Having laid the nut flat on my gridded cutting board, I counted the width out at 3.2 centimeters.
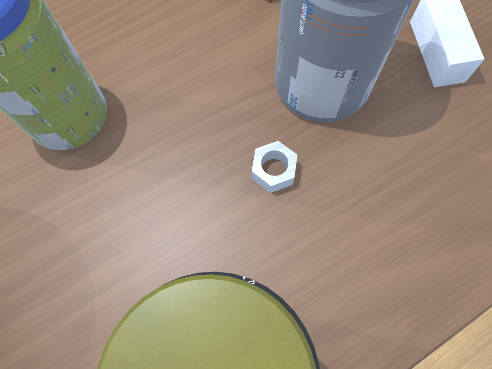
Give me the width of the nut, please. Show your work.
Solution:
True size = 3.2 cm (from the question)
Answer: 3.2 cm
